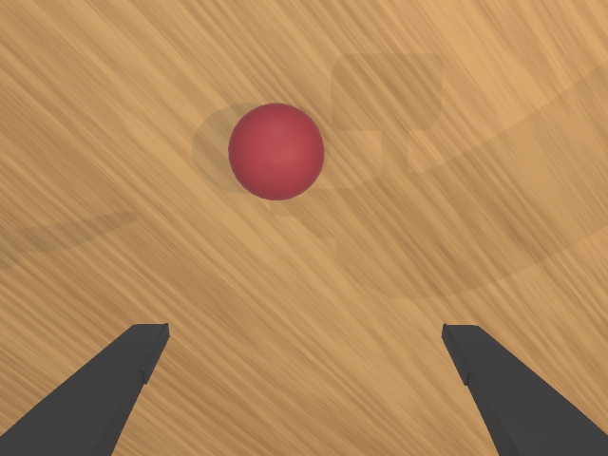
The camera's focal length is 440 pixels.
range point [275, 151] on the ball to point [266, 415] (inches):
9.3
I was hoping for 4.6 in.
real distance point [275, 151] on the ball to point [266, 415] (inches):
9.3
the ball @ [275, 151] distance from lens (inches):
9.2
